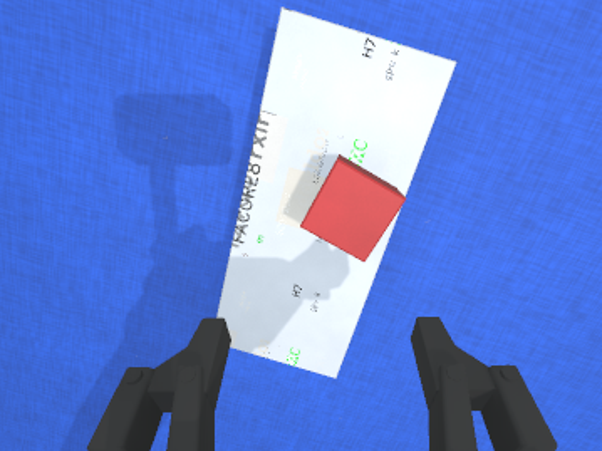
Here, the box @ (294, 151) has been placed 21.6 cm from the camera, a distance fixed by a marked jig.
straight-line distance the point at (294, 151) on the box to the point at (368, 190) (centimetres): 6.3
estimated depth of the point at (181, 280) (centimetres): 30.1
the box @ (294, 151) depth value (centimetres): 21.6
